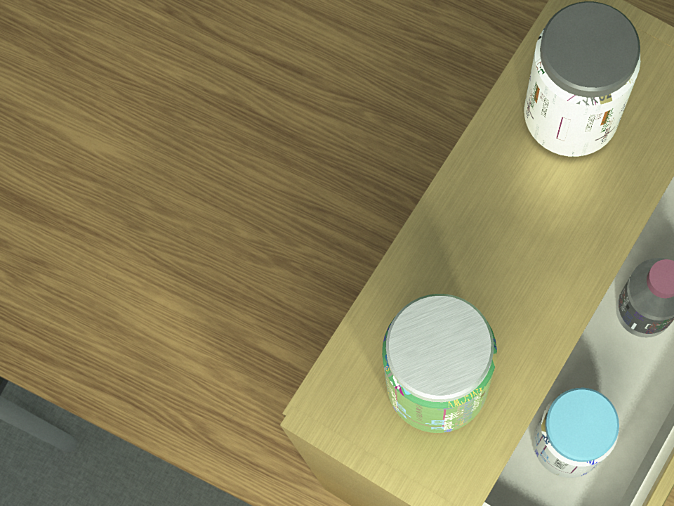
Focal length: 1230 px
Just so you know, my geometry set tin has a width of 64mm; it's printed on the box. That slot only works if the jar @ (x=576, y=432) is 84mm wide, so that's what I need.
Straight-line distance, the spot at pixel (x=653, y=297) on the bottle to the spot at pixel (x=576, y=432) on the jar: 136mm.
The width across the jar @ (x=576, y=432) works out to 61mm.
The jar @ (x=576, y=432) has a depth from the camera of 984mm.
